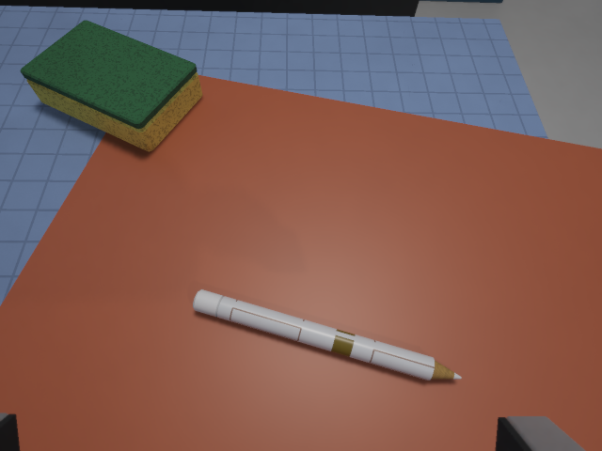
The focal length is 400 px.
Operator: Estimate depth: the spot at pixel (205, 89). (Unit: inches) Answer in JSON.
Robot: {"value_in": 11}
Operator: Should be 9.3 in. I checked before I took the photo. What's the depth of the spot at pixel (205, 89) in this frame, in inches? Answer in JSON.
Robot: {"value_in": 9.3}
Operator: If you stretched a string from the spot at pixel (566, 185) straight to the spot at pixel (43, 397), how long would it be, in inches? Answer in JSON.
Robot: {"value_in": 10.2}
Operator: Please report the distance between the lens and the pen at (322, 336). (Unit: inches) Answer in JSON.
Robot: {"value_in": 6.3}
